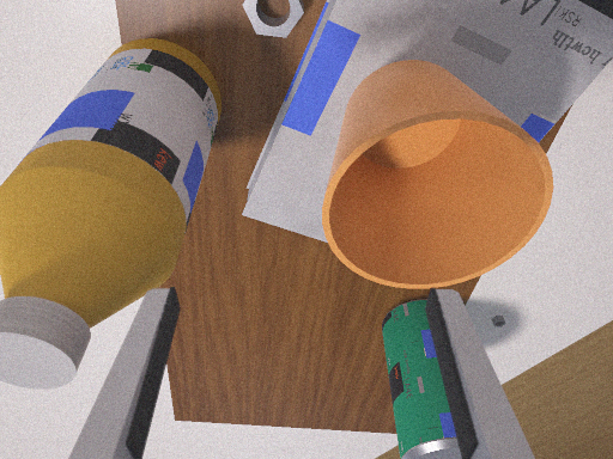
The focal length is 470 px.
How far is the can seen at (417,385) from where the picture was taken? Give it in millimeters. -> 329 mm.
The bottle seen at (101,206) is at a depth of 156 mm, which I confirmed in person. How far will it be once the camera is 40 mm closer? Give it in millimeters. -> 116 mm.
